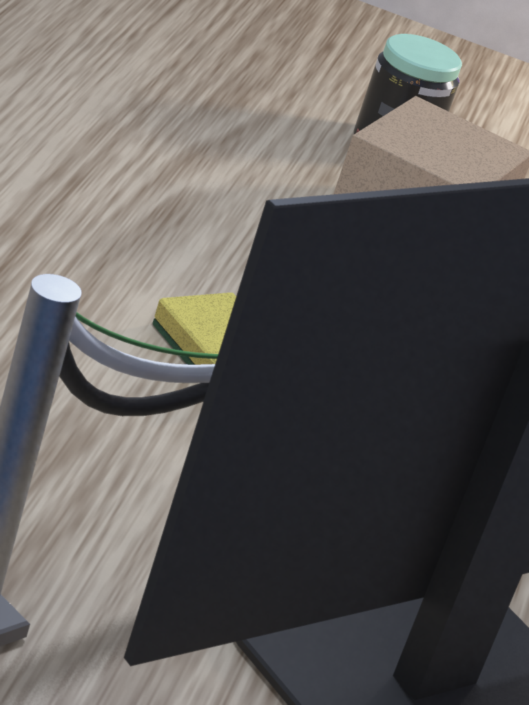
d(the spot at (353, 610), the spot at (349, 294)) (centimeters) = 26.8
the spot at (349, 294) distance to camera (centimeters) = 118.5
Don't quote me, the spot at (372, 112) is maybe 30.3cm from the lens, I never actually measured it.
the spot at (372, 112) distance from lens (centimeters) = 212.3
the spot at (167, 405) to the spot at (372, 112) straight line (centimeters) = 80.5
